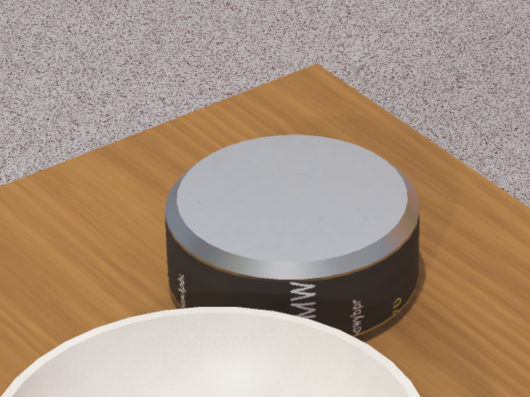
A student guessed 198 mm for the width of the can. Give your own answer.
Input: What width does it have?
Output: About 85 mm
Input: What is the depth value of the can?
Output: About 908 mm
